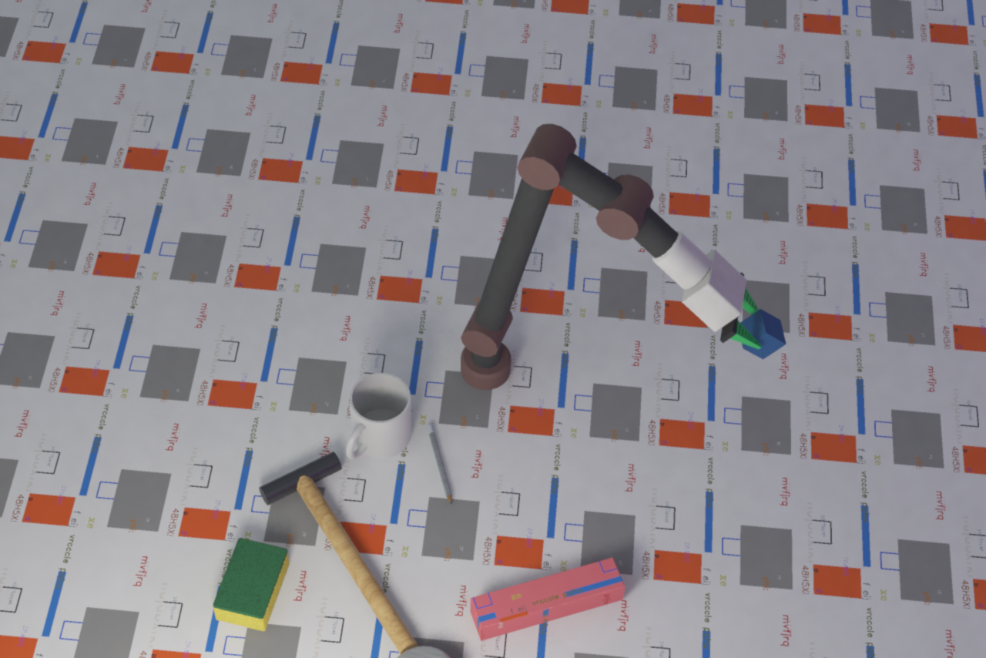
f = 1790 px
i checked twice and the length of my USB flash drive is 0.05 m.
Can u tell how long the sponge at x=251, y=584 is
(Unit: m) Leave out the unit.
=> 0.11
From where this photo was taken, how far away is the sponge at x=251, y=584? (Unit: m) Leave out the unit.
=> 2.25
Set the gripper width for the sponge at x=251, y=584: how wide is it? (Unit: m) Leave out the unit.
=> 0.07
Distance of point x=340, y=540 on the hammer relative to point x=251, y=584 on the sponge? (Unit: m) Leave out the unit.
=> 0.13
